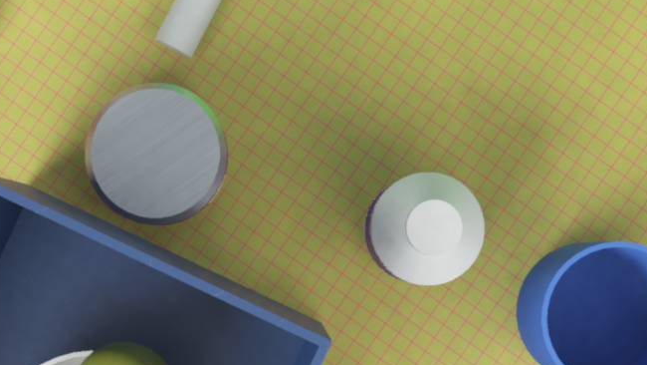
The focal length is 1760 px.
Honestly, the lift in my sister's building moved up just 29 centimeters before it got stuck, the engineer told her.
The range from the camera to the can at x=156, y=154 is 104 centimeters.
